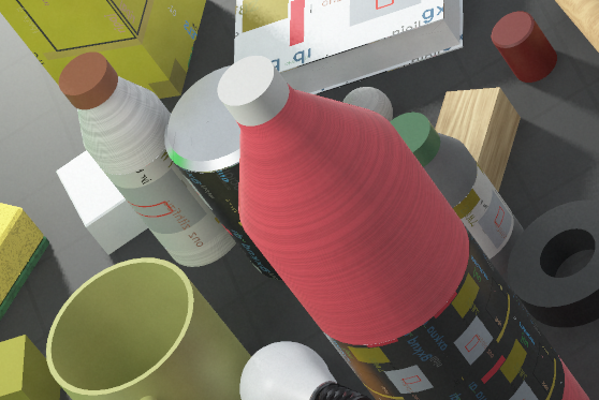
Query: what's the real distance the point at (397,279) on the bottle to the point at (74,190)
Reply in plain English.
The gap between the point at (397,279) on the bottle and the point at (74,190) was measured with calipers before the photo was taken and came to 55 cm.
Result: It comes to 55 cm.
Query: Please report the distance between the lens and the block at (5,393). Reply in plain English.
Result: 306 cm from the camera.
